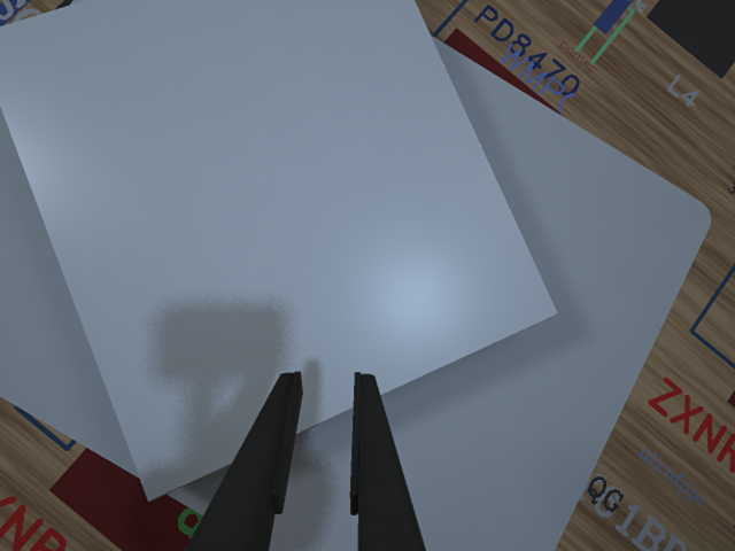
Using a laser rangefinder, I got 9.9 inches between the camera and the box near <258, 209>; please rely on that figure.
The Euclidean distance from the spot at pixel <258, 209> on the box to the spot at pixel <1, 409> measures 8.3 inches.
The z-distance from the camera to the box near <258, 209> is 9.9 inches.
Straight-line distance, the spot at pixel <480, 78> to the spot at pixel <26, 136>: 12.2 inches.
